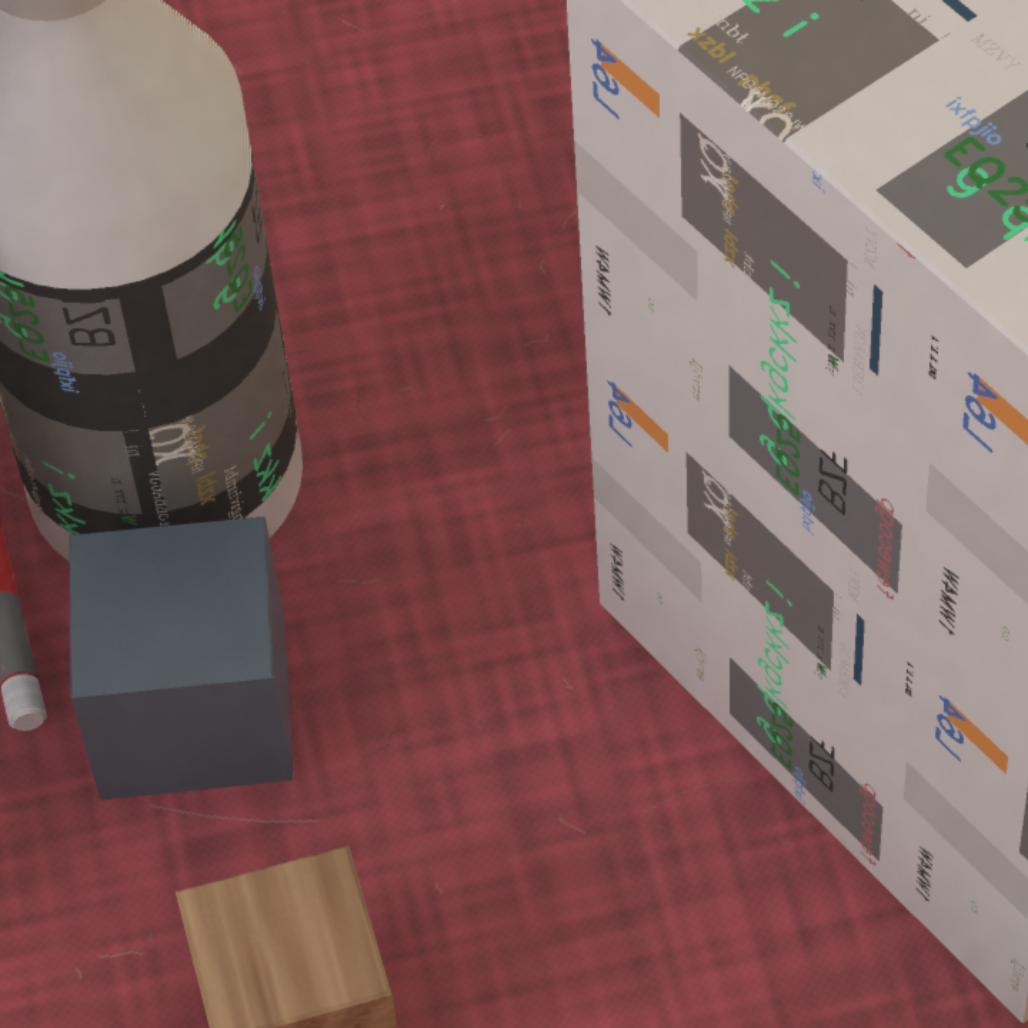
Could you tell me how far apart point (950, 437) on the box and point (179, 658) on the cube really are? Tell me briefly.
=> Estimated: 21.5 cm.
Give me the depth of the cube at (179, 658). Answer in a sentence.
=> I'd say 77.1 cm.
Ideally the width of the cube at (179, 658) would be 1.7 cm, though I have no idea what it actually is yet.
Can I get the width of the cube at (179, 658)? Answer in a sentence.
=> I'd put it at 4.8 cm.
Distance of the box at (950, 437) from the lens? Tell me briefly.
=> Maybe 64.1 cm.
